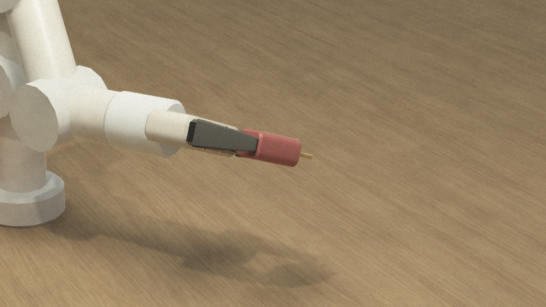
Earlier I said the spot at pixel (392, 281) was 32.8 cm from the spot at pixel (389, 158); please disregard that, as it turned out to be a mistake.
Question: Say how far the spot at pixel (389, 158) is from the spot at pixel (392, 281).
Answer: 32.1 cm

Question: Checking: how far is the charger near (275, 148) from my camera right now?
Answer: 99.8 cm

